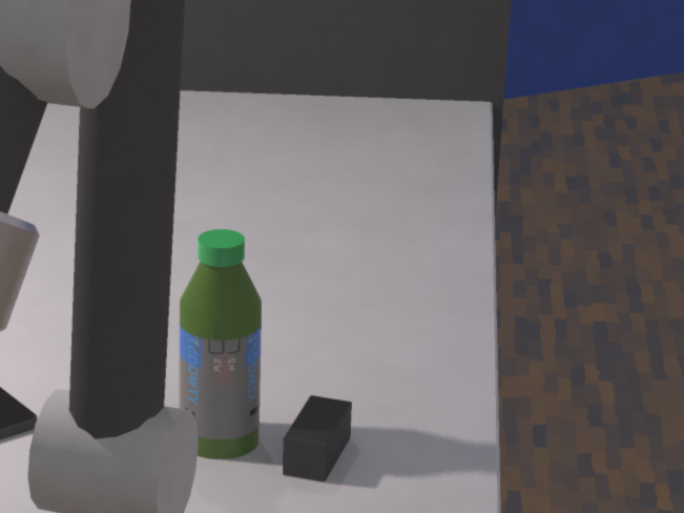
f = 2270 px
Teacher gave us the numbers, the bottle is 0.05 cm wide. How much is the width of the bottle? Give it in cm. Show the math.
0.05 cm can't be right, so I'll go by the picture.
Distance from the camera ≈ 146.3 cm
Opposite edges: (180, 344), (260, 344)
Apparent size = 260 - 180 = 80 px
True size = distance from the camera · apparent size / focal length = 146.3 · 80 / 2270 = 5.2 cm
